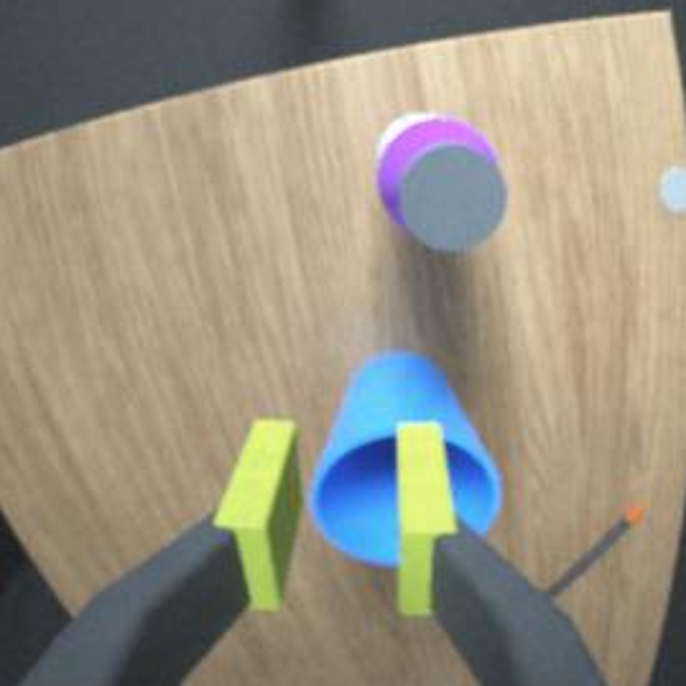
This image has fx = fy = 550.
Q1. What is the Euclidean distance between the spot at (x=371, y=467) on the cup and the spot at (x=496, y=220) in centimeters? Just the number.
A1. 18.3

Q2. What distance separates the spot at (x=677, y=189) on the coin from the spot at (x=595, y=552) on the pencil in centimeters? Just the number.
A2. 26

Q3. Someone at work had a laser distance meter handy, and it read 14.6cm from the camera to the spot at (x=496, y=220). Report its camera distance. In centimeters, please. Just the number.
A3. 14.6

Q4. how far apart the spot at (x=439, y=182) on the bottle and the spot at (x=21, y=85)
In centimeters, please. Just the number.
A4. 142.3

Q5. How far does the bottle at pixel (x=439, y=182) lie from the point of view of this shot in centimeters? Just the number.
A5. 14.3

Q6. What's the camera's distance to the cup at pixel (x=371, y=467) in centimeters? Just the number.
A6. 29.6

